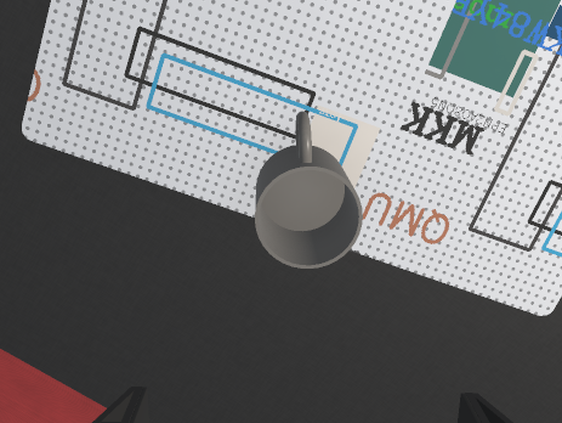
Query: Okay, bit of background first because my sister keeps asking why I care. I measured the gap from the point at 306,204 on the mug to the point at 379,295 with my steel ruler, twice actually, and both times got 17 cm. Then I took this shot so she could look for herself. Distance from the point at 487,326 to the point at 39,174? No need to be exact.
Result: about 64 cm
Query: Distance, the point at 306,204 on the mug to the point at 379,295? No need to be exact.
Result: 17 cm
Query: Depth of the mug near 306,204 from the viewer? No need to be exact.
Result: about 75 cm
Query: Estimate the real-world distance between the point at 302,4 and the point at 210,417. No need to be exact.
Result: about 59 cm
